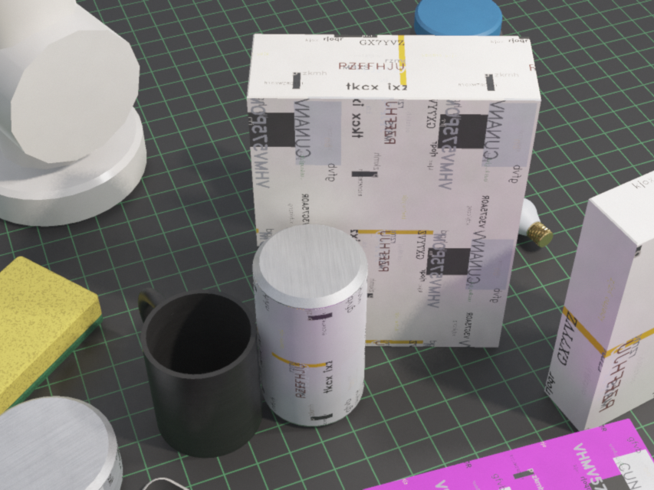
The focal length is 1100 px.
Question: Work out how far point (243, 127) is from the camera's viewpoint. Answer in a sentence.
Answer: The camera is 90.1 cm from point (243, 127).

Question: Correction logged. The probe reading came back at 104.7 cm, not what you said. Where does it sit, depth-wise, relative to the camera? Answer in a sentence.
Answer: The stated value is 104.7 cm.

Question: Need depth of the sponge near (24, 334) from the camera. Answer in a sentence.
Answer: The camera is 83.4 cm from the sponge near (24, 334).

